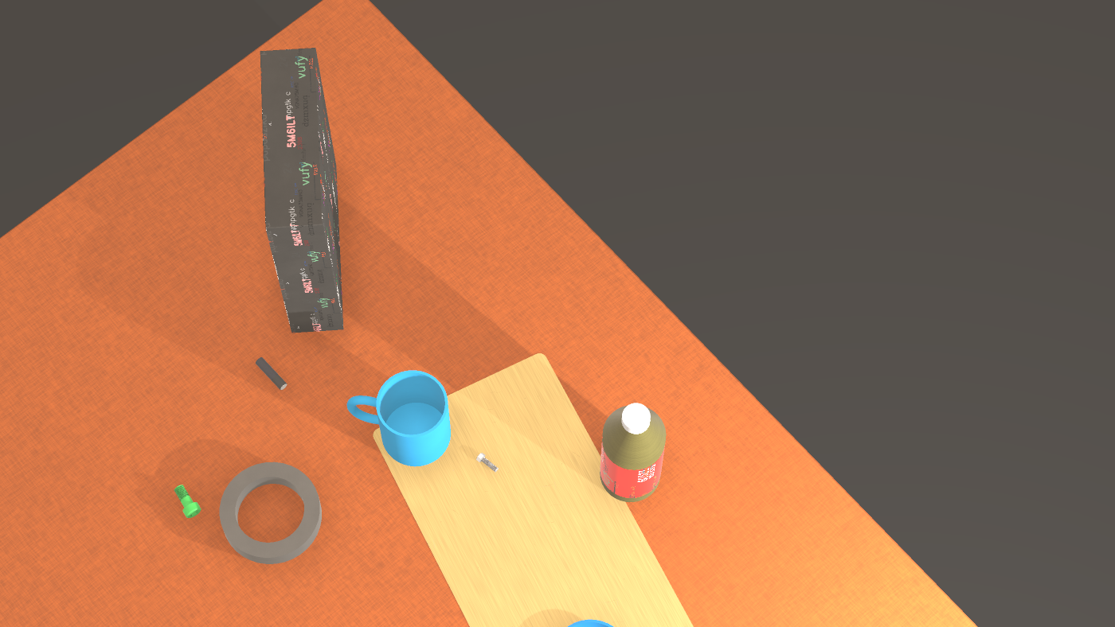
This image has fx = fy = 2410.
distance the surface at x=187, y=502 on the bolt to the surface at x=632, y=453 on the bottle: 0.5m.
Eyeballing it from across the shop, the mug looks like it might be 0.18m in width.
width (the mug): 0.1m.
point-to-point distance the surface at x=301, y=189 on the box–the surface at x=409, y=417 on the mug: 0.34m.
